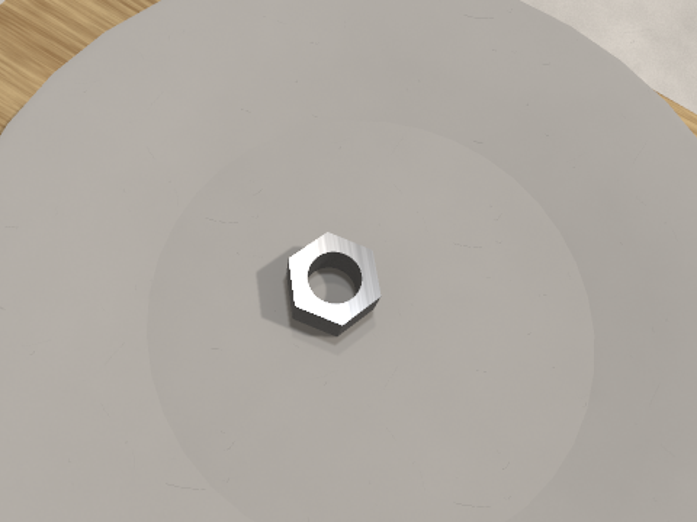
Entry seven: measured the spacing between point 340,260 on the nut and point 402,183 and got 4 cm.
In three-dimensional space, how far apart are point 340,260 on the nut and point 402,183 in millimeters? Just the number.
40
